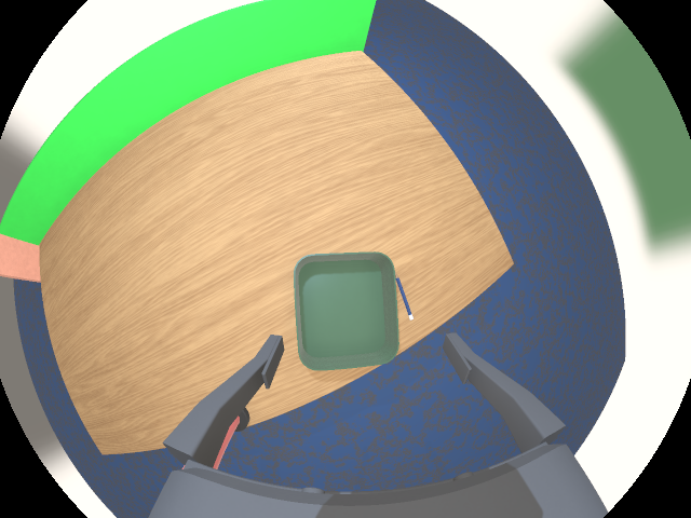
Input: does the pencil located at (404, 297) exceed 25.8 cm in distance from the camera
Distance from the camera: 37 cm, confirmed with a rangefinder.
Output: yes
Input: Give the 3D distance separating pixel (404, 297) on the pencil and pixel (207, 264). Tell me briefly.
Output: Straight line: 34 cm.
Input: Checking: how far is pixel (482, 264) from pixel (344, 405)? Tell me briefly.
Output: I get 79 cm.
